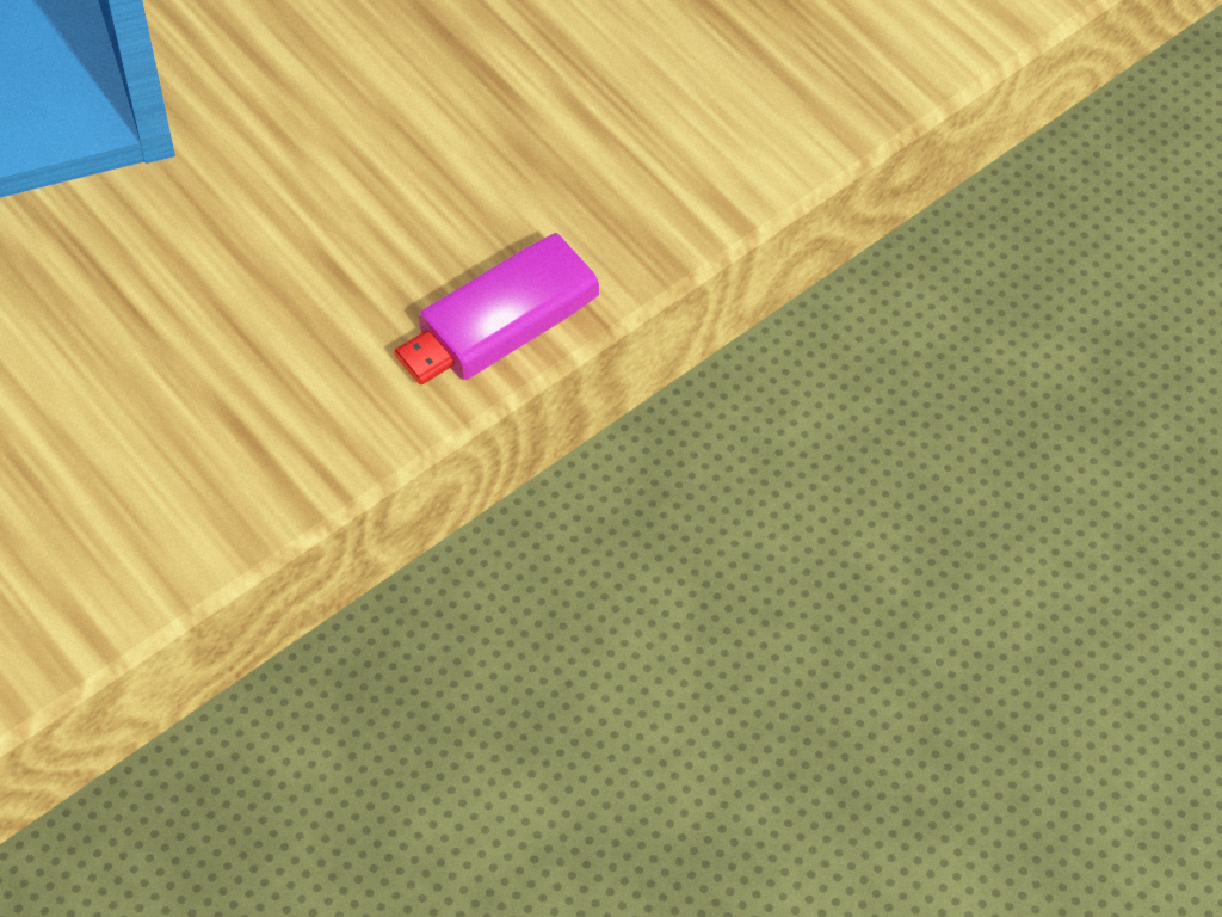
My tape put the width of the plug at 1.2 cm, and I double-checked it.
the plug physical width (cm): 1.2
